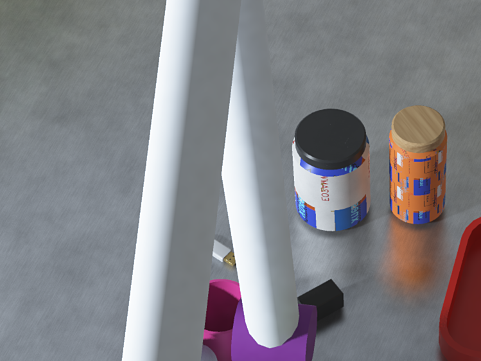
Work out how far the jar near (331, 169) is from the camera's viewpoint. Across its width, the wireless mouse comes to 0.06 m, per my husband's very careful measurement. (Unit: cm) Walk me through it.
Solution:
Actual size ≈ 8.0 cm
Opposite edges: (294, 170), (369, 169)
Size in the image = sqrt((369 - 294)^2 + (170 - 169)^2) = 75 px
Focal length ≈ 2010 px
Distance = focal length * actual size / size in the image = 2010 * 8.0 / 75 = 214.4 cm
